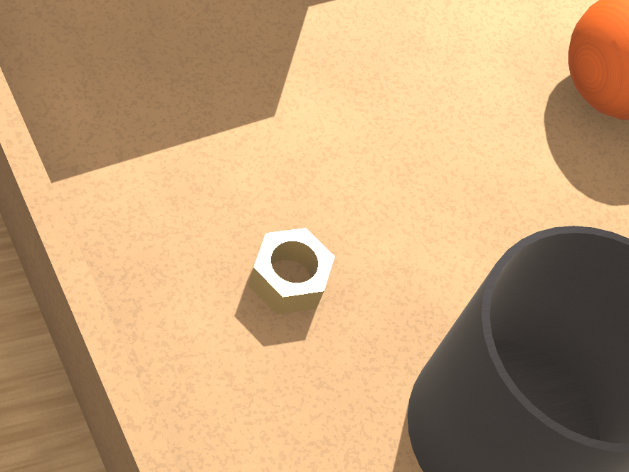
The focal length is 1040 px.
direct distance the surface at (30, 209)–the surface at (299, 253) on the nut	5 in.
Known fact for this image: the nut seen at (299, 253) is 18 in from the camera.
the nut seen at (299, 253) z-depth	18 in.
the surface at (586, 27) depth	20 in.
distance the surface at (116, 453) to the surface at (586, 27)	12 in.
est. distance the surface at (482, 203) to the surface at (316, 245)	4 in.
